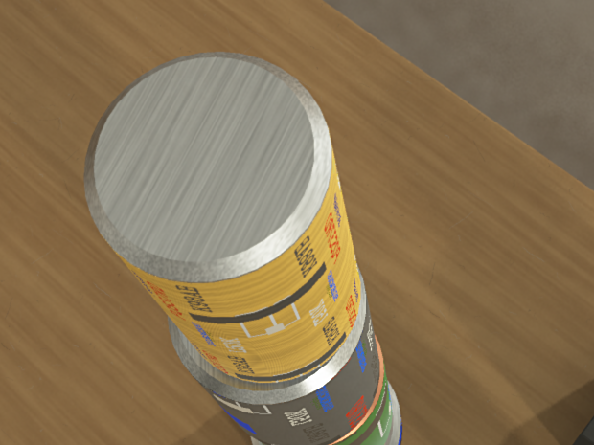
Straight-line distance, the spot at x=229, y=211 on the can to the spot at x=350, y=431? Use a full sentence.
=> A straight line from the spot at x=229, y=211 on the can to the spot at x=350, y=431 would be 227mm long.
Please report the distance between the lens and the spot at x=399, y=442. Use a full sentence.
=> Along the camera's viewing axis, the spot at x=399, y=442 is 595mm out.
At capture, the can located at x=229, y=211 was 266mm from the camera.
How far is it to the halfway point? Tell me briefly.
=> That would be 133mm.
